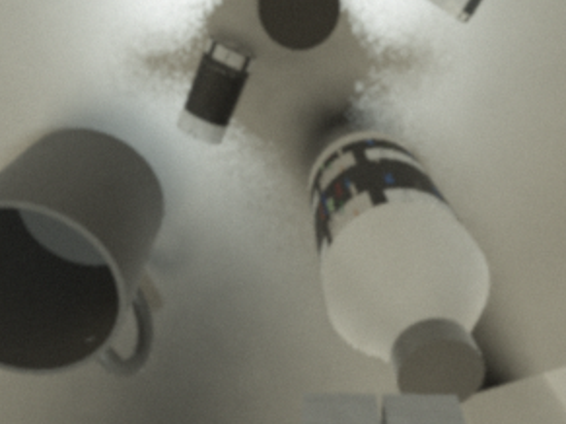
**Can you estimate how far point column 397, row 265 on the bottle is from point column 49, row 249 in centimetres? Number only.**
23.8

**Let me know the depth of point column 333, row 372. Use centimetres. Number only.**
42.1

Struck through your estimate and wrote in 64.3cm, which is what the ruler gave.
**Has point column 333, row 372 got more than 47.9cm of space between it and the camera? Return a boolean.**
true

